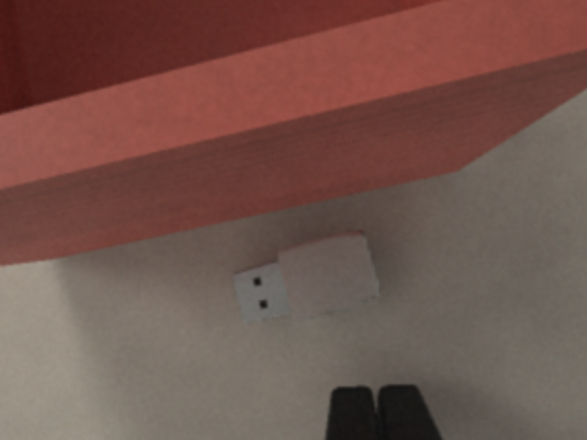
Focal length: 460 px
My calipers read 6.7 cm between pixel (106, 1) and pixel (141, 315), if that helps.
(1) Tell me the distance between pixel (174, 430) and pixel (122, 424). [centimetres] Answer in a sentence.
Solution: I get 1.1 cm.
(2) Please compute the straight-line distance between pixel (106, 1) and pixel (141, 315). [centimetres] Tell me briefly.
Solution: Straight line: 6.7 cm.
